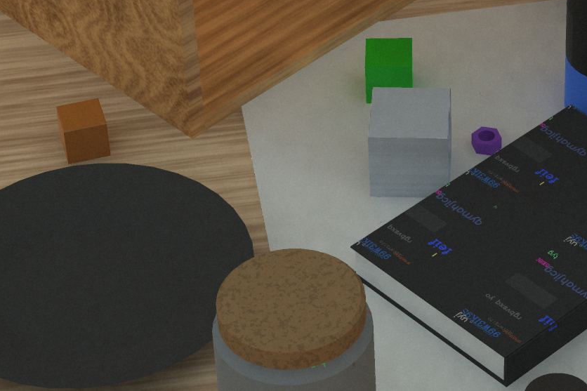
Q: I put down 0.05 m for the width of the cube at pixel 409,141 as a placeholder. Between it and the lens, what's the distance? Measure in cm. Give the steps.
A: Real size ~ 4.8 cm
Edge pixels: (368, 141), (450, 143)
Apparent size = sqrt((450 - 368)**2 + (143 - 141)**2) = 82 px
Focal length ~ 2300 px
Depth = focal length * real size / apparent size = 2300 * 4.8 / 82 = 134.6 cm
